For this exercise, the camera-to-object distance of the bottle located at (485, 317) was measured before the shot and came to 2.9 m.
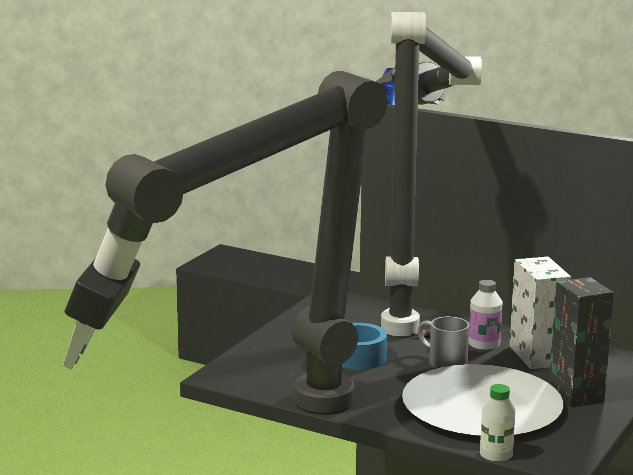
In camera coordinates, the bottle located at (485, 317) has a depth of 2.9 m.
